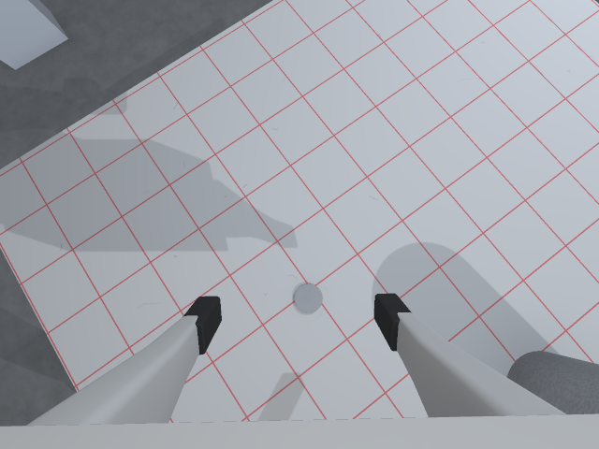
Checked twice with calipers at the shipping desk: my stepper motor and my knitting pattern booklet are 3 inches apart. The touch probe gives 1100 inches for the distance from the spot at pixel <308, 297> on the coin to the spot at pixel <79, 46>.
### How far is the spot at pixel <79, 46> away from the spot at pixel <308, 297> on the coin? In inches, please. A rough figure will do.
That 1100 inches doesn't fit this picture. I'd estimate 54 inches.

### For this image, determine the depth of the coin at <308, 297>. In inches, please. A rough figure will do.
7 inches.

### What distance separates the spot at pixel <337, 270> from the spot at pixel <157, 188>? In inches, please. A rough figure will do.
6 inches.

